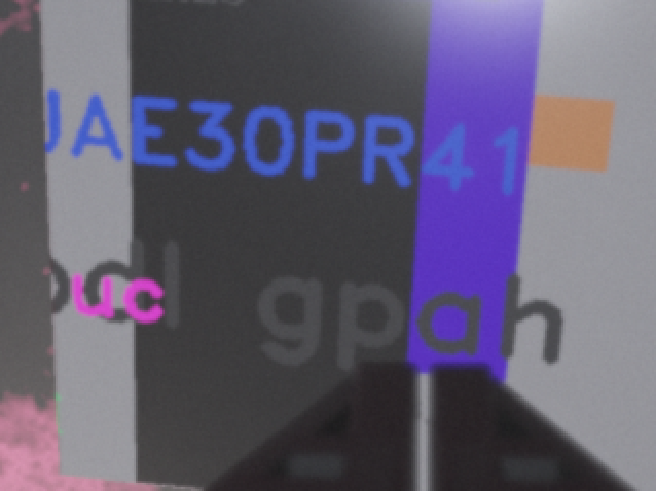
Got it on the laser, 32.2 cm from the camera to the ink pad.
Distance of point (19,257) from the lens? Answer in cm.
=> 28.8
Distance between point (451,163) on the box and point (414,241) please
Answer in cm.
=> 1.4
